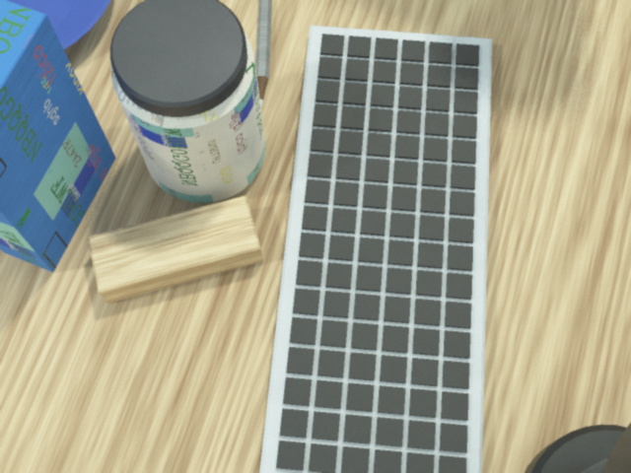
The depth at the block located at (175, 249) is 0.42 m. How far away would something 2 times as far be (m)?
0.84 m
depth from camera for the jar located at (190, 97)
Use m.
0.361 m
